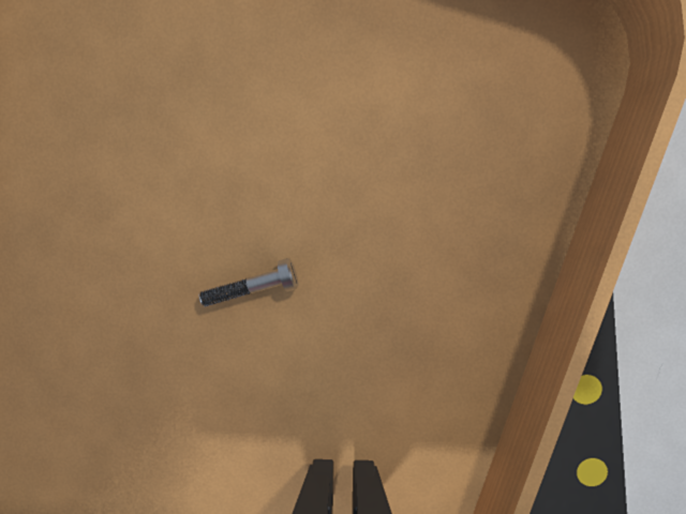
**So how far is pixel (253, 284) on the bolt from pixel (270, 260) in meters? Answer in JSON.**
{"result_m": 0.01}

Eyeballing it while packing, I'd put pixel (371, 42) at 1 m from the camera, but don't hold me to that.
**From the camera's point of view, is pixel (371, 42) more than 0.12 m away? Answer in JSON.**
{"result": true}

